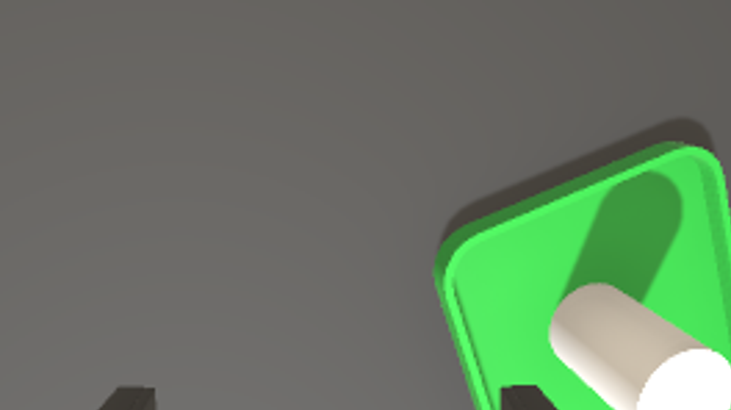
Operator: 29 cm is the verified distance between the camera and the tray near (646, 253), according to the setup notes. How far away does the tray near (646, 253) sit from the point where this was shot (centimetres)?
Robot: 29 cm.
